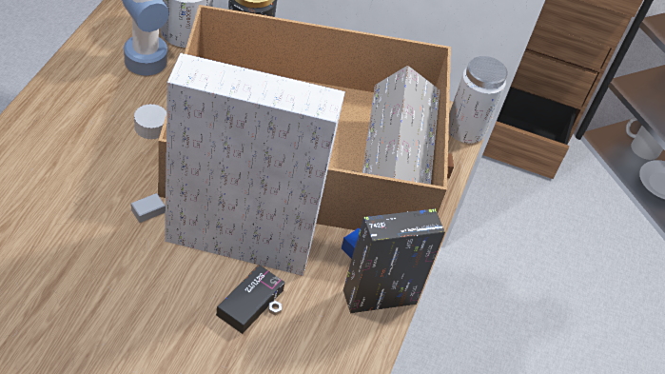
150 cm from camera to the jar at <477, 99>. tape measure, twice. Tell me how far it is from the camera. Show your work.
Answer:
Distance = 150.0 cm (as stated)
So the depth is 150.0 cm.
